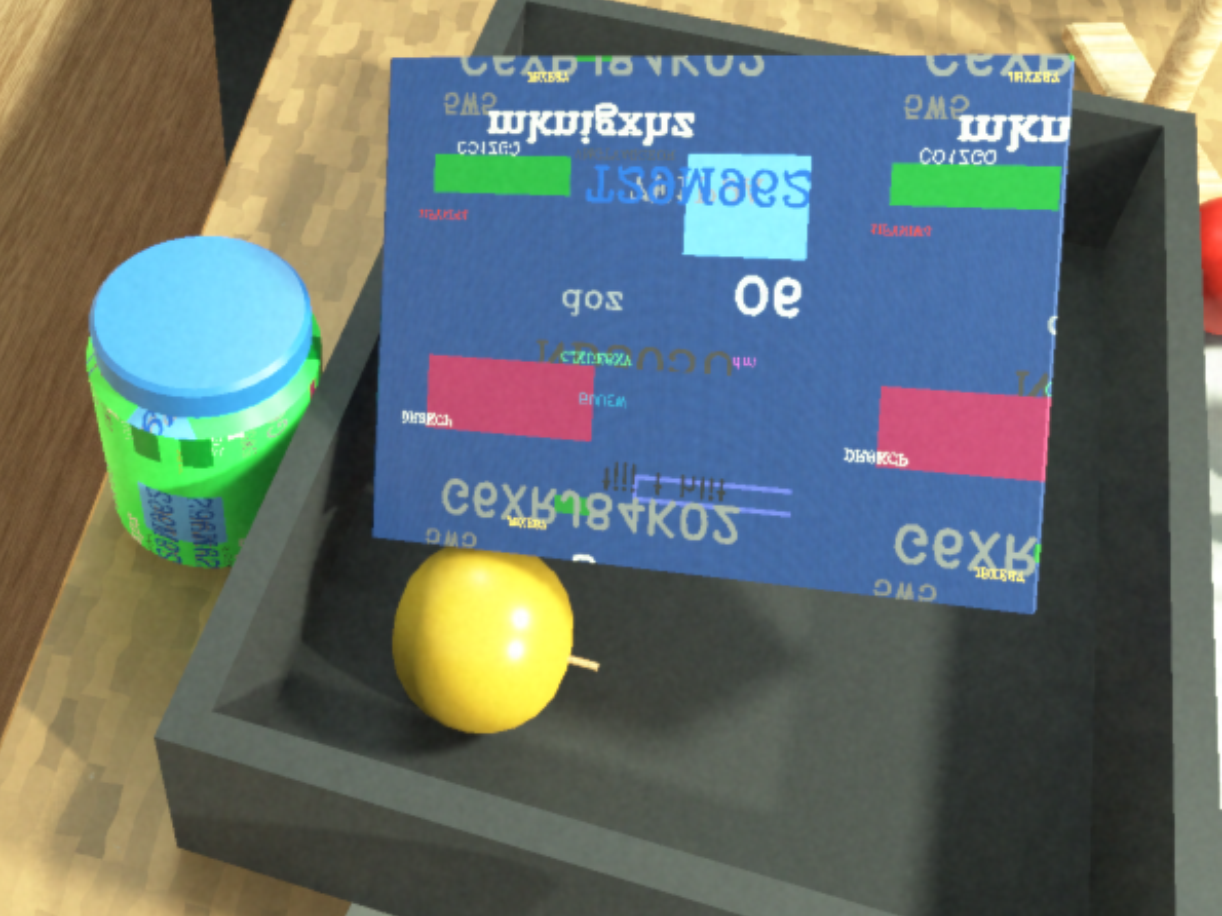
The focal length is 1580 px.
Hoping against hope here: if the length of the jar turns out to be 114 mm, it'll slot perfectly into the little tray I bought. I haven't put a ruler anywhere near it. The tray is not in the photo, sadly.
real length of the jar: 115 mm
